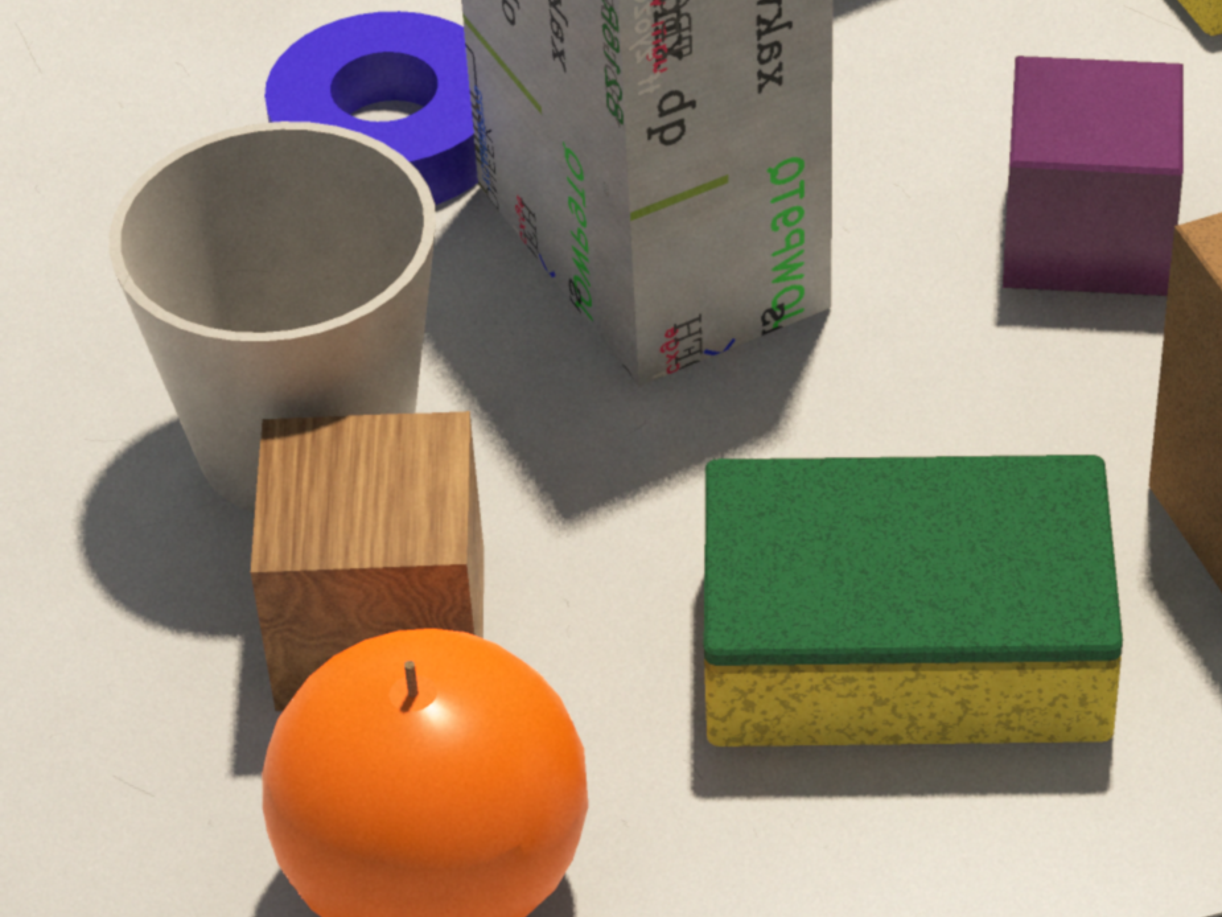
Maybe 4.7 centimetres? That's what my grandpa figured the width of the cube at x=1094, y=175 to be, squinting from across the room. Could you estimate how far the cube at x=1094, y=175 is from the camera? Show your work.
Real size ≈ 4.8 cm
Opposite edges: (1008, 171), (1181, 180)
Apparent size = √((1181 - 1008)² + (180 - 171)²) = 173 px
Focal length ≈ 3480 px
Distance = focal length × real size / apparent size = 3480 × 4.8 / 173 = 96.6 cm
